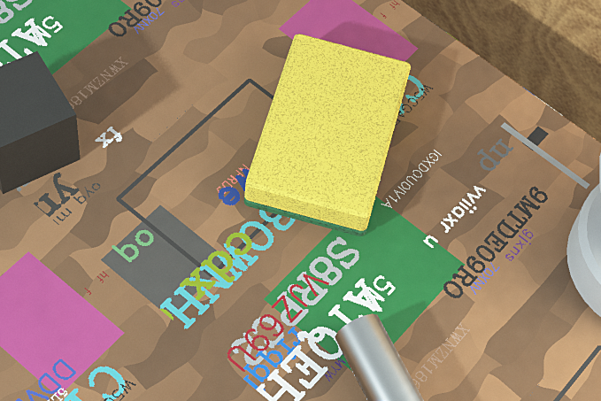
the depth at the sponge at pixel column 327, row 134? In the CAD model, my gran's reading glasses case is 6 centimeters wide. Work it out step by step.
Real size ~ 7.3 cm
Edge pixels: (267, 117), (388, 151)
Size in the image = sqrt((388 - 267)**2 + (151 - 117)**2) = 126 px
Focal length ~ 1460 px
Distance from the camera = focal length * real size / size in the image = 1460 * 7.3 / 126 = 84.6 cm
